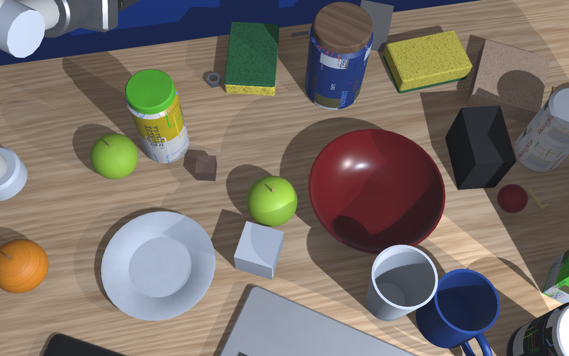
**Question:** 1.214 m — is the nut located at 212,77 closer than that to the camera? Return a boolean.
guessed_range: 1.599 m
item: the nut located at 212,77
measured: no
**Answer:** True.

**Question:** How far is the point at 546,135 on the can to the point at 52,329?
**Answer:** The distance from the point at 546,135 on the can to the point at 52,329 is 0.674 m.

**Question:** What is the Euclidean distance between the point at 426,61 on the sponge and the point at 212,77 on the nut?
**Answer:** The point at 426,61 on the sponge and the point at 212,77 on the nut are 0.324 m apart.

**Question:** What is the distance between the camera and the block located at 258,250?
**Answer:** The camera depth at the block located at 258,250 is 0.718 m.

